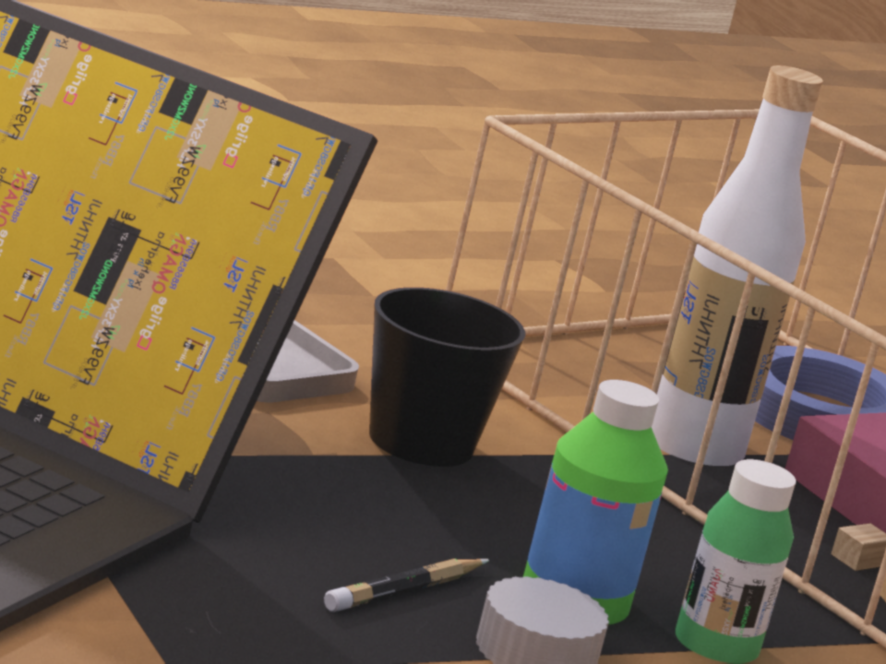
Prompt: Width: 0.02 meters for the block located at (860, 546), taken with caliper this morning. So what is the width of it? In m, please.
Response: 0.02 meters

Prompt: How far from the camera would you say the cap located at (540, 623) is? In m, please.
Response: 0.89 meters

